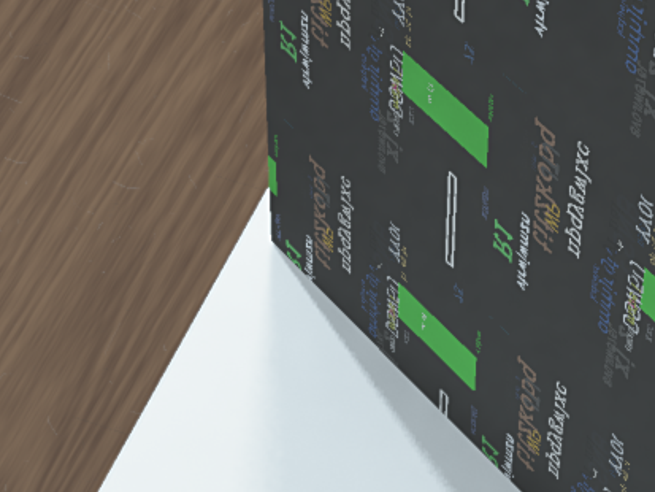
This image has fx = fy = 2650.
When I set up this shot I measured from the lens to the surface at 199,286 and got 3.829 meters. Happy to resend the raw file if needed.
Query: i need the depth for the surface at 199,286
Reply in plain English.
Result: It's 3.829 meters, as stated.
